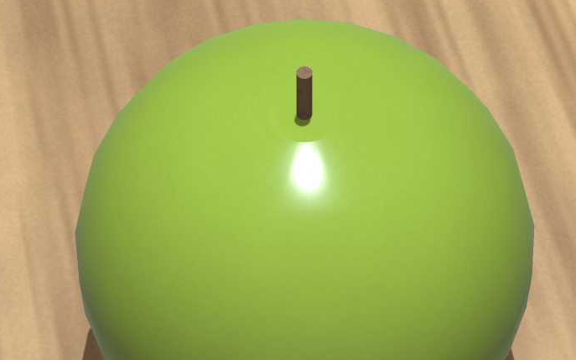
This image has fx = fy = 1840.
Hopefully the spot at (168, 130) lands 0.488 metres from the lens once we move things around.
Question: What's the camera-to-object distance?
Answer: Its depth is about 0.298 metres.

